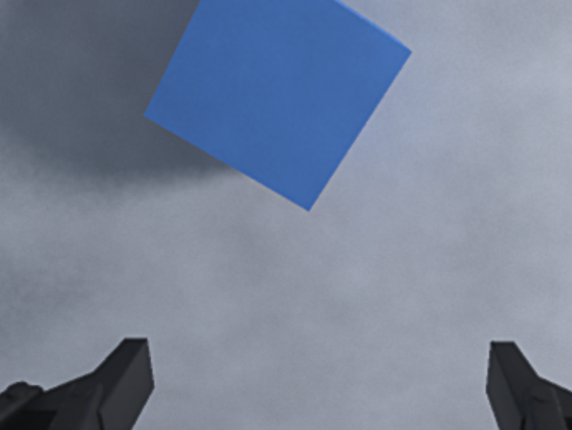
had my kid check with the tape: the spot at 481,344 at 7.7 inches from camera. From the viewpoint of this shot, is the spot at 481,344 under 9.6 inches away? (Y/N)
Y.
